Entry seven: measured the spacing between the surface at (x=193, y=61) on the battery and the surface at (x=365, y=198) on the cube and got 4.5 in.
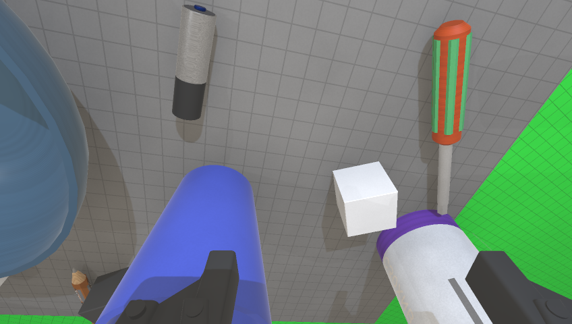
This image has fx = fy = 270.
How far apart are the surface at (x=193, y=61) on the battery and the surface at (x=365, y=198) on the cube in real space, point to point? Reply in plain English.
Measured point to point, the surface at (x=193, y=61) on the battery and the surface at (x=365, y=198) on the cube are 4.5 in apart.

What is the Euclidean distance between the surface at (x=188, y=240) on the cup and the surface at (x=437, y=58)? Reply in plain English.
Taking depth into account, the surface at (x=188, y=240) on the cup and the surface at (x=437, y=58) are 5.6 in apart.

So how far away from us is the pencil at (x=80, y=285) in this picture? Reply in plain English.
The depth of the pencil at (x=80, y=285) is 8.5 in.

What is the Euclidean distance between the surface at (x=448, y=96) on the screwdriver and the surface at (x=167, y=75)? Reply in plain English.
Between the surface at (x=448, y=96) on the screwdriver and the surface at (x=167, y=75), the distance is 5.7 in.

